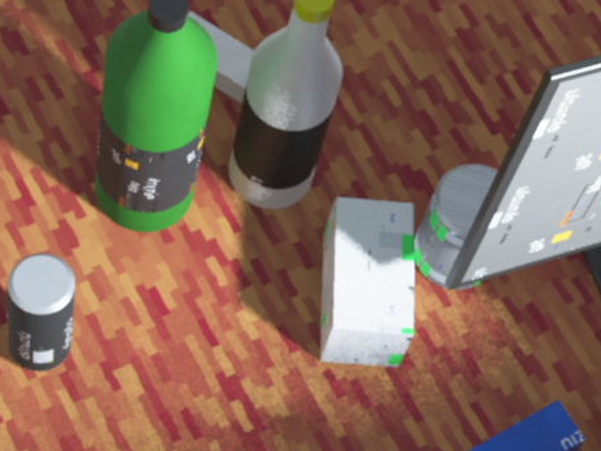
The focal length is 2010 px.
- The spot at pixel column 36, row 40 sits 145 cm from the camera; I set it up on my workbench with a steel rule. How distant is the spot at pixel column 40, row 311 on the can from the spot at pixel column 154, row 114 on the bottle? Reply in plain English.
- As the crow flies, the spot at pixel column 154, row 114 on the bottle to the spot at pixel column 40, row 311 on the can is 14 cm.
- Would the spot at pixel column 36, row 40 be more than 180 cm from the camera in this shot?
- no
